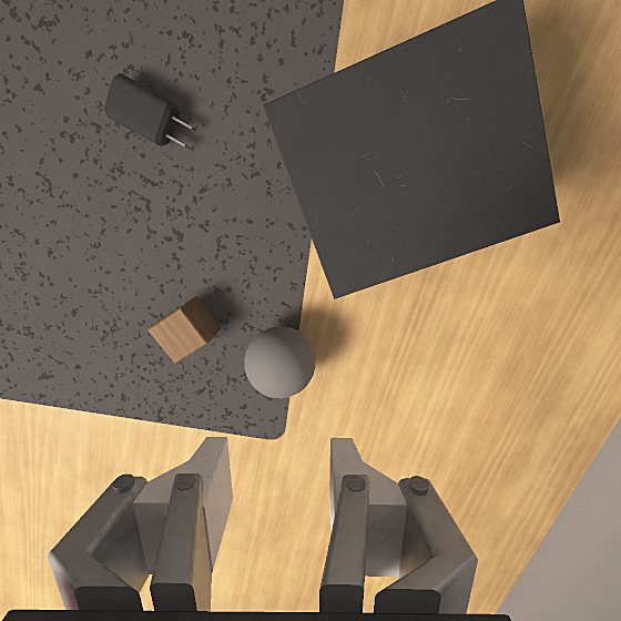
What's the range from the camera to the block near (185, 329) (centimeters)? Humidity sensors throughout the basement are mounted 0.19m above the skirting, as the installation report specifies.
27.1
